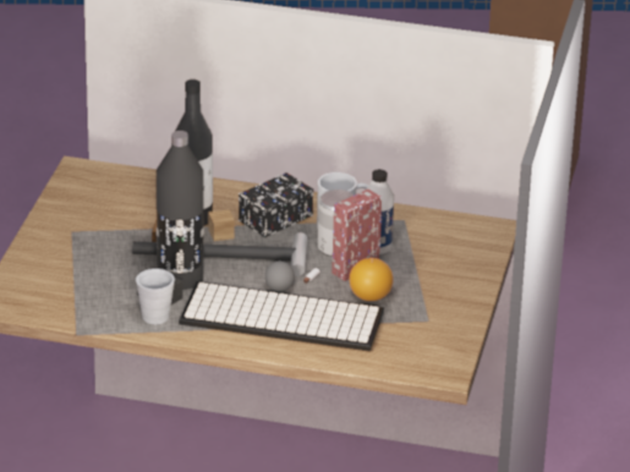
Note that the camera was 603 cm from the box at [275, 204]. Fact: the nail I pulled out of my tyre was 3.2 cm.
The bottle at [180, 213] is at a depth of 576 cm.
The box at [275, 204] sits 603 cm from the camera.
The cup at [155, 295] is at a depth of 570 cm.
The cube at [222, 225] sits 602 cm from the camera.
